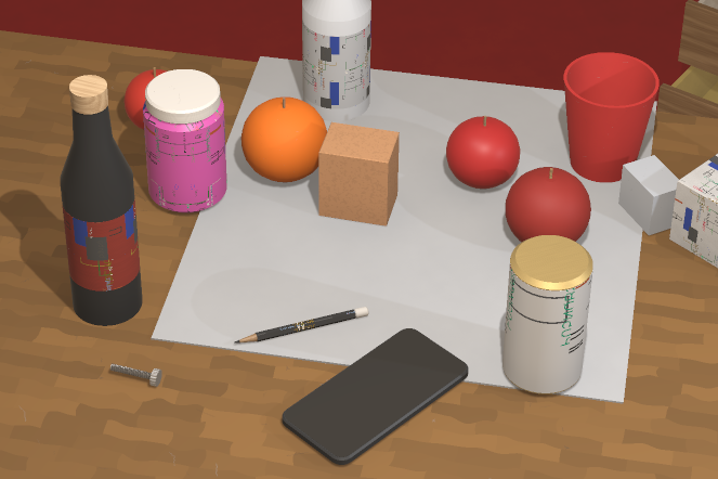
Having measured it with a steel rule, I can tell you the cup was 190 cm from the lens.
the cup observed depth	190 cm
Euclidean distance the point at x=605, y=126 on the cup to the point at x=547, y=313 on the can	30 cm
